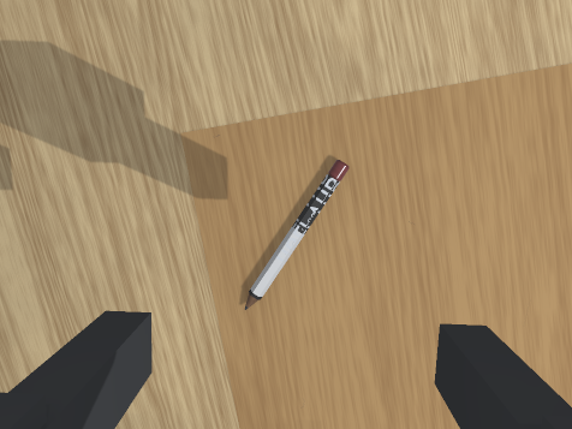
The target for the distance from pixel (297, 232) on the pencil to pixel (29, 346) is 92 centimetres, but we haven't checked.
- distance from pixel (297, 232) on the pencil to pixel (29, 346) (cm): 17.5
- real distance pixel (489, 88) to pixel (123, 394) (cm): 22
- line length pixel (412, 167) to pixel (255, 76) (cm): 9.8
